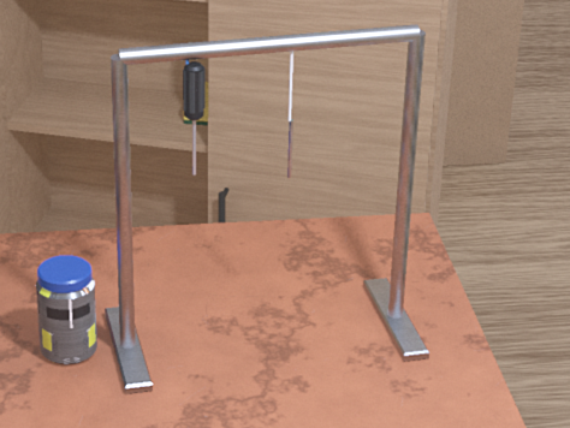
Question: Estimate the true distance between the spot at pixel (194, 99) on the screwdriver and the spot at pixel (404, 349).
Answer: 1.3 ft

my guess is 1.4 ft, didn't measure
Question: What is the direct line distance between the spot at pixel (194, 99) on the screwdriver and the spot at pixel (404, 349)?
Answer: 1.3 ft

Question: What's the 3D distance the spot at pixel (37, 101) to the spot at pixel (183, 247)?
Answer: 2.1 ft

